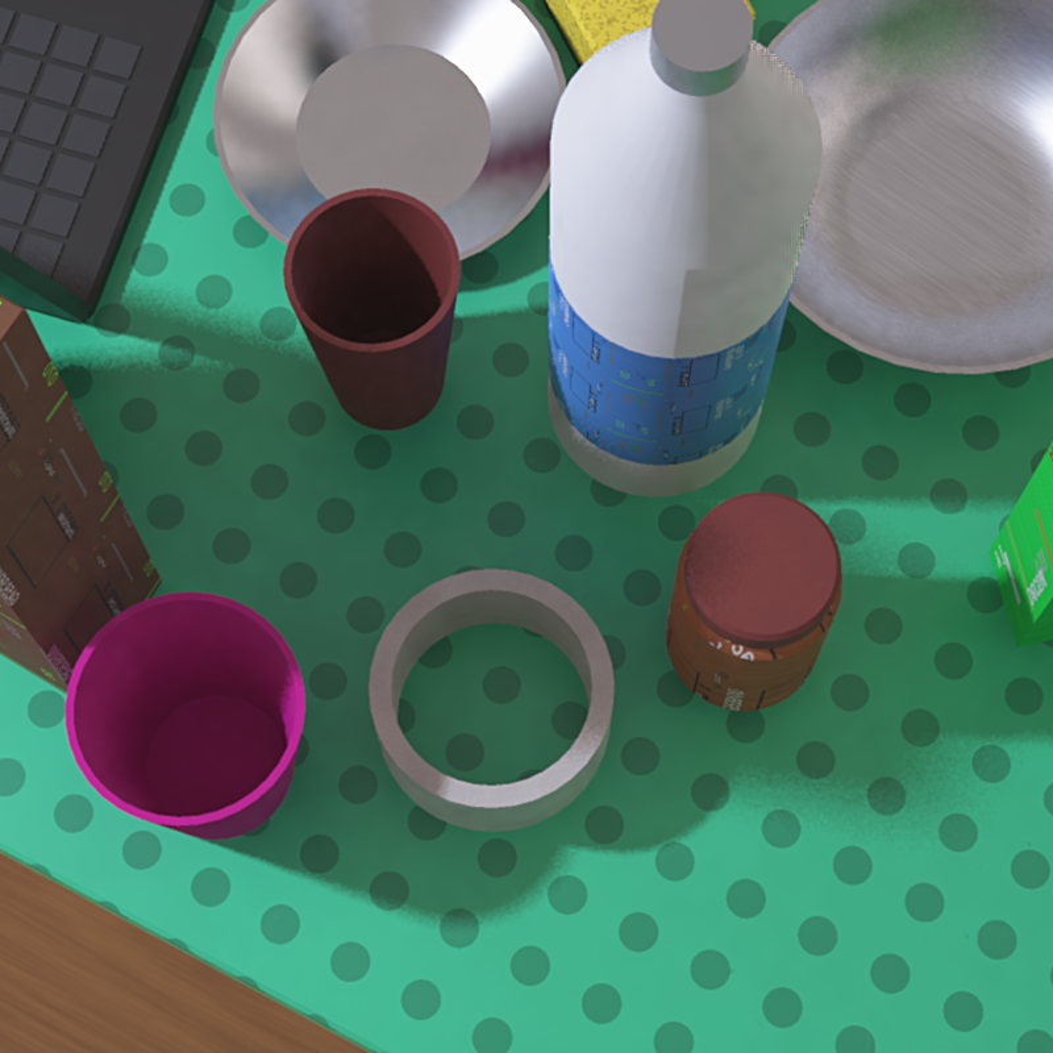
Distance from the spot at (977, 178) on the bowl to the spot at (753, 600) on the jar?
about 260 millimeters

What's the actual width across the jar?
about 61 millimeters

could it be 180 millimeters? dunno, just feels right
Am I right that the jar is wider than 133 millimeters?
nope

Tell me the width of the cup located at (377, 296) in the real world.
about 64 millimeters

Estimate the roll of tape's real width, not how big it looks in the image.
about 92 millimeters

